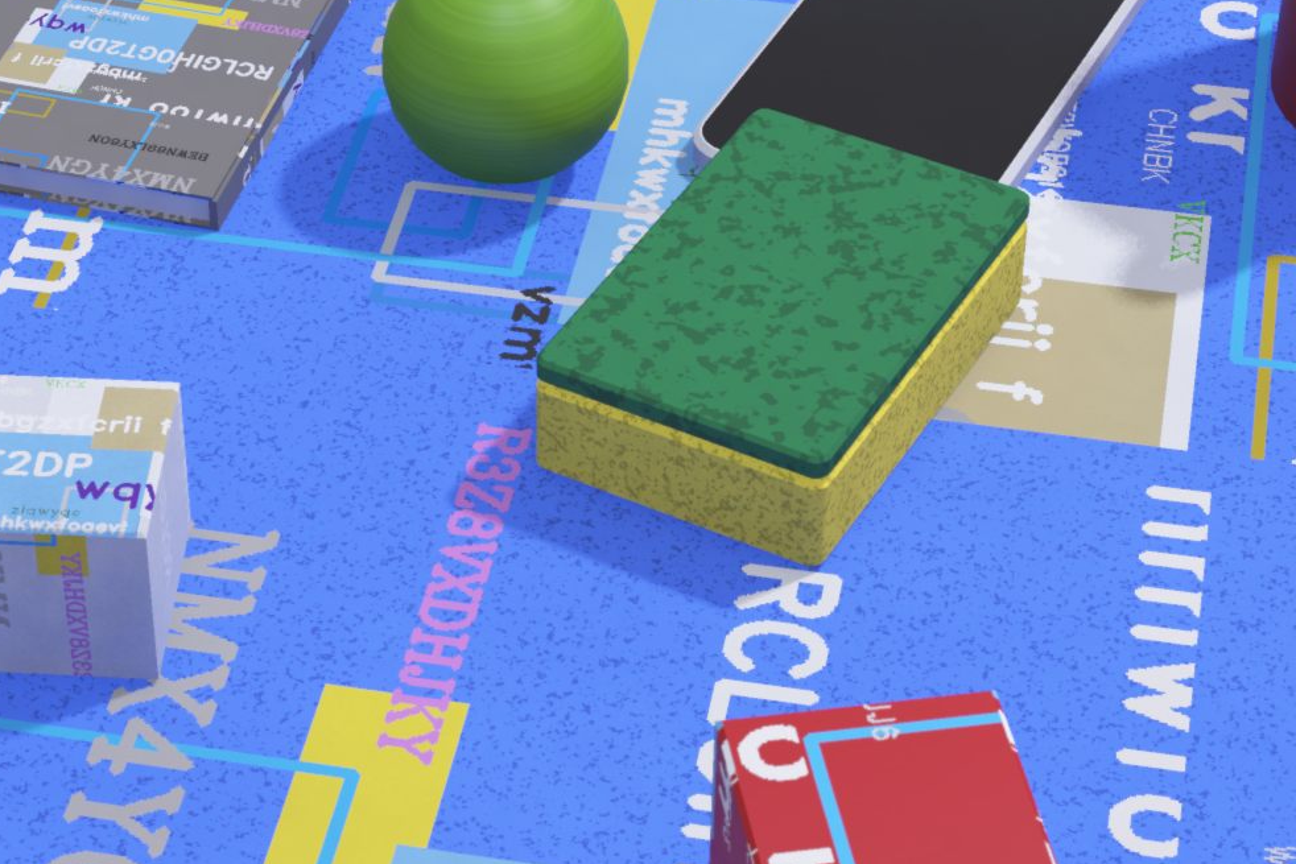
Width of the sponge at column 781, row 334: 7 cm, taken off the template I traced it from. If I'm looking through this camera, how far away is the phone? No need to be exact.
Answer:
90 cm
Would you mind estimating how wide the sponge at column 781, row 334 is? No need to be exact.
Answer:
7 cm
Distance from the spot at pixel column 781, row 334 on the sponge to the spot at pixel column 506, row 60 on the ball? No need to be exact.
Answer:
10 cm
